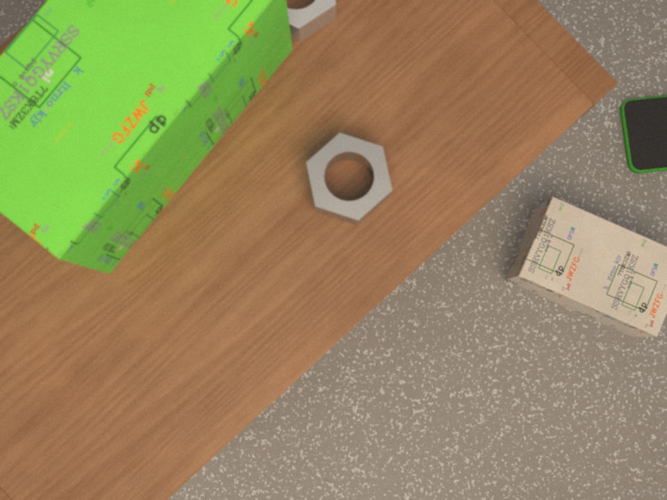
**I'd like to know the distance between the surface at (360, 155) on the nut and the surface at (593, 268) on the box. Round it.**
17 in

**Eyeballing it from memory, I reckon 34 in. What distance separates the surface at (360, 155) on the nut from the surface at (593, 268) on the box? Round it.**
17 in

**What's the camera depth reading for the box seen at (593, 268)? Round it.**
30 in

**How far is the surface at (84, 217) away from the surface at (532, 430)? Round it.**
23 in

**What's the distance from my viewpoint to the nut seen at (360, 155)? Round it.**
14 in

